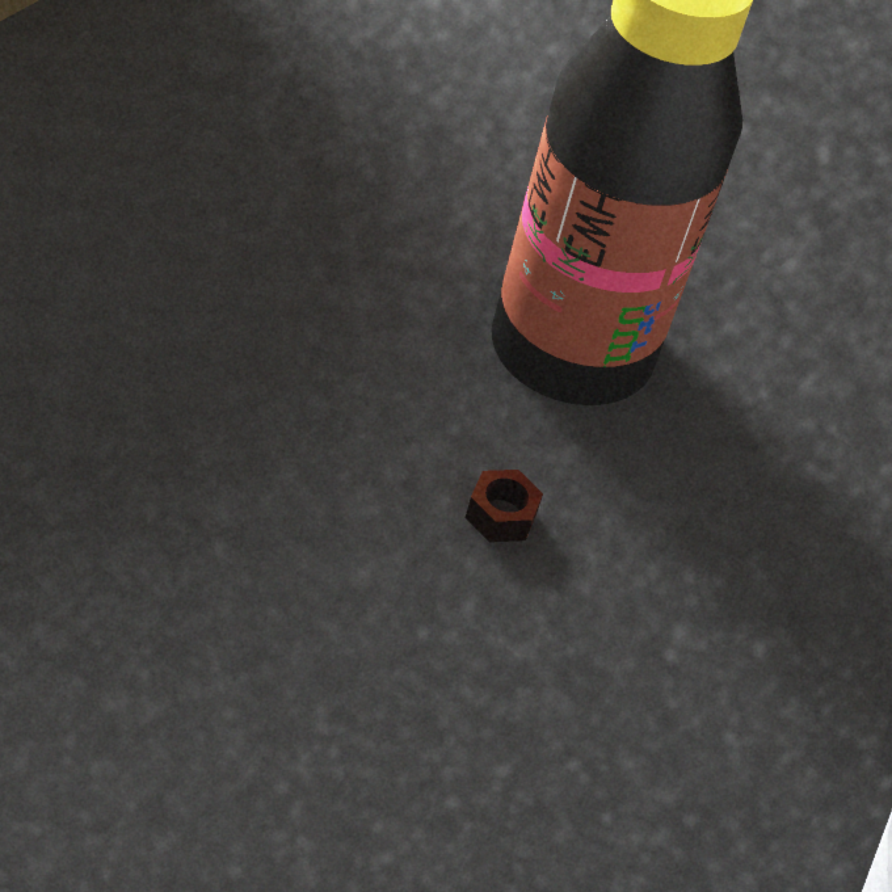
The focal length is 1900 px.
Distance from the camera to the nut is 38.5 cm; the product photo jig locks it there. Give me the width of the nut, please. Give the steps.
Depth ≈ 38.5 cm (as stated)
Edges: (472, 493), (534, 518)
Size in pixels = √((534 - 472)² + (518 - 493)²) = 67 px
Physical size = depth · size in pixels / focal length = 38.5 · 67 / 1900 = 1.4 cm
